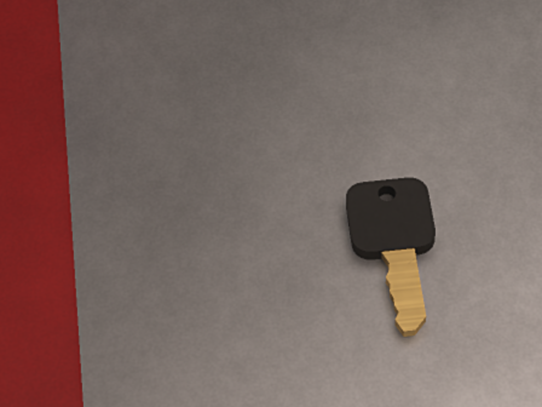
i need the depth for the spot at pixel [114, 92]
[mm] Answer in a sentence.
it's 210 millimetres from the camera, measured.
The distance from the camera to the spot at pixel [114, 92] is 210 millimetres.
